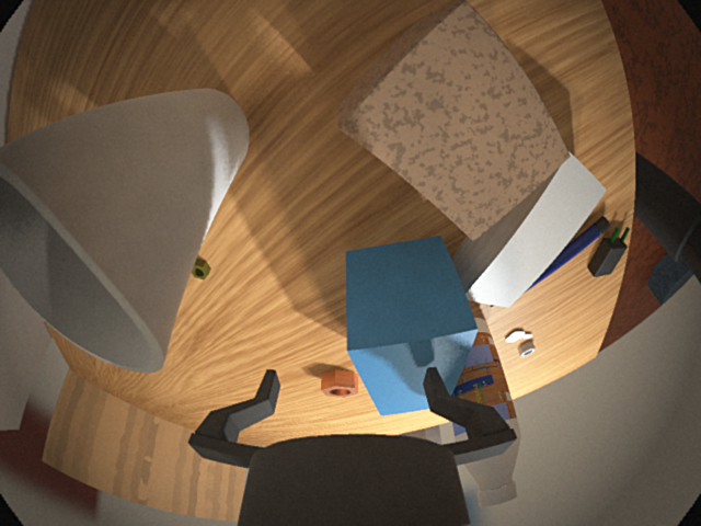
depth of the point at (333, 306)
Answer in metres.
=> Approximately 0.19 m.
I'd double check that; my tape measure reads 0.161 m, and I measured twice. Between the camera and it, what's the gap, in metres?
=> The depth is 0.161 m.
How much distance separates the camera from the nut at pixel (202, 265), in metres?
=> That's 0.128 m.
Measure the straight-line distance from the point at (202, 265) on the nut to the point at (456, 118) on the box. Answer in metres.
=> I get 0.137 m.
